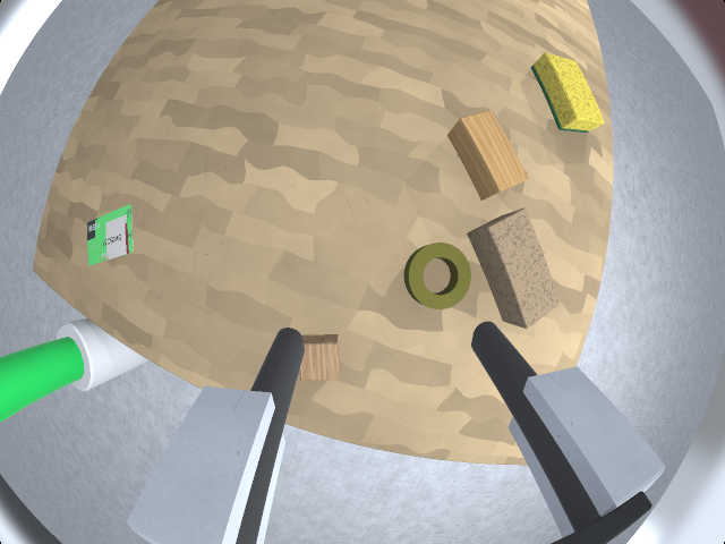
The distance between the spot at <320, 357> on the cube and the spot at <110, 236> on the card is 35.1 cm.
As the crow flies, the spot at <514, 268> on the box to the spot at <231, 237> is 32 cm.
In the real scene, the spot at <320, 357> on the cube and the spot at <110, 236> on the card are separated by 35.1 cm, point to point.
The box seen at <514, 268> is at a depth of 26.9 cm.
